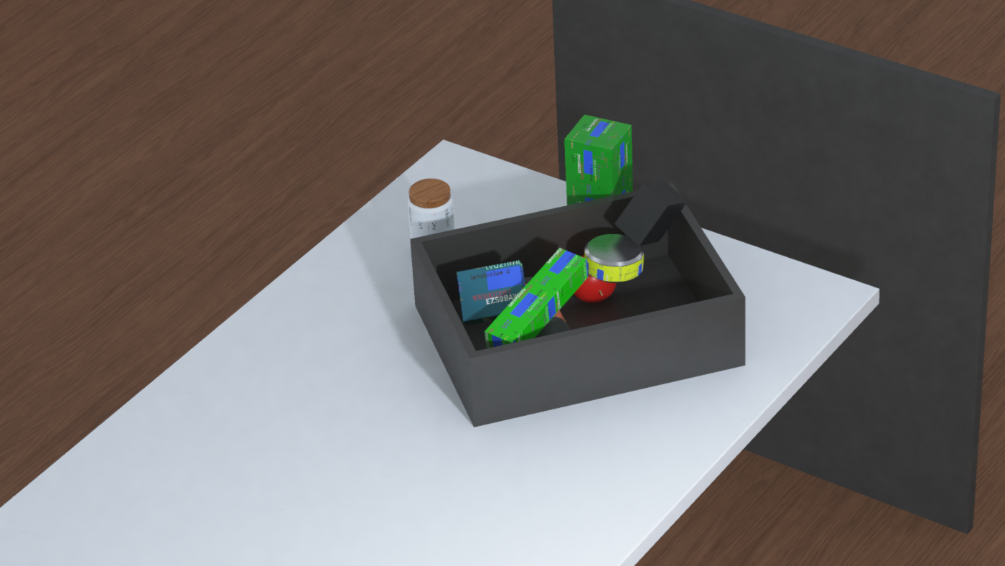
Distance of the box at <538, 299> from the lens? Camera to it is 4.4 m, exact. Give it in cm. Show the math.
Distance from the camera: about 440.0 cm (from the question)
No estimate is needed, so the answer is 440.0 cm.
